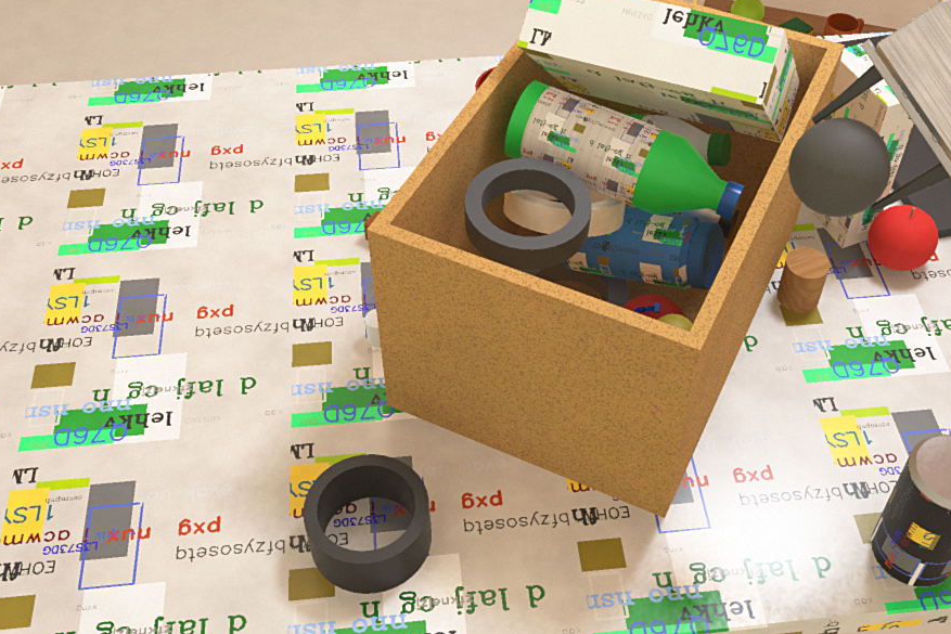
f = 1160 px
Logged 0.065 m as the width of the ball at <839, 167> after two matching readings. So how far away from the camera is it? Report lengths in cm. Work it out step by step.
Physical size ≈ 6.5 cm, as given
Edges: (788, 167), (889, 167)
Apparent size = 889 − 788 = 101 px
Distance = focal length × physical size ÷ apparent size = 1160 × 6.5 ÷ 101 = 74.7 cm
